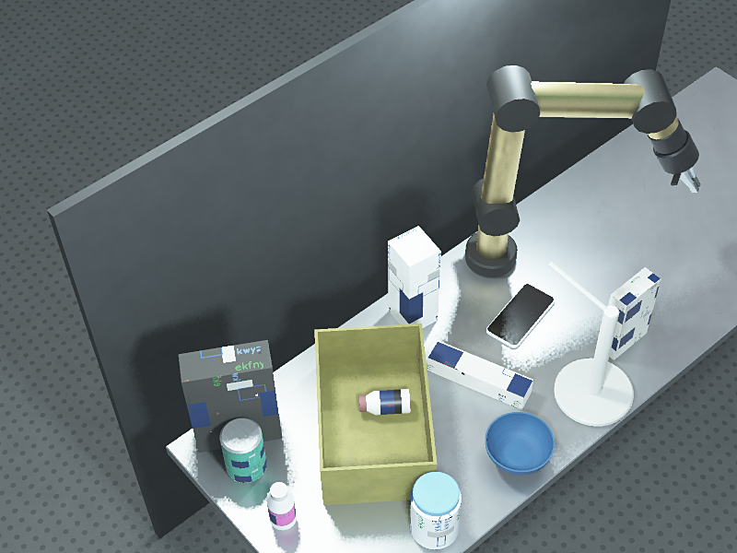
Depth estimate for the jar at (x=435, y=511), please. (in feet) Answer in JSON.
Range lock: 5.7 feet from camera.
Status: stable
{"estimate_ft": 5.7}
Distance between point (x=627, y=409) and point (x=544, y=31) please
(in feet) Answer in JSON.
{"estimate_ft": 2.4}
